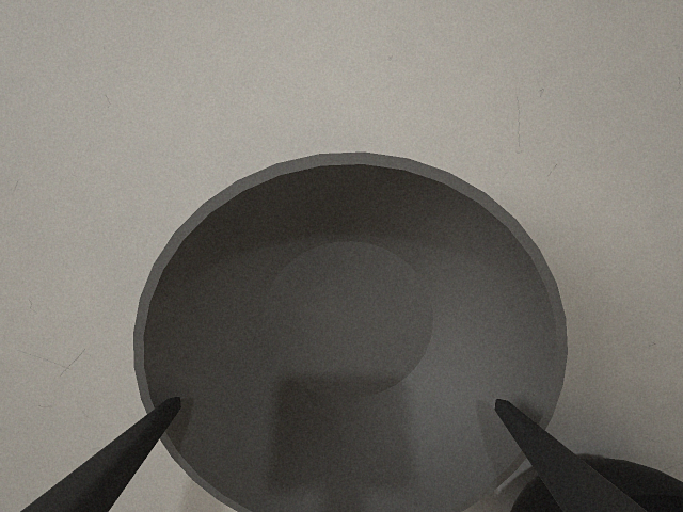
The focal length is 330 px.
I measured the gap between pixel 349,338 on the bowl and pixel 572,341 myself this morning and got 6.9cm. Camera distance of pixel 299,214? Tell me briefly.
That's 8cm.

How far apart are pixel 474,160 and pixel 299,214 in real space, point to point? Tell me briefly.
It comes to 4.9cm.

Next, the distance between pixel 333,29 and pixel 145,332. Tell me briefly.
Straight line: 8.3cm.

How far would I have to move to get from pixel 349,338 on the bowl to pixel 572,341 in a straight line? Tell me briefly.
According to the information above, 6.9cm.

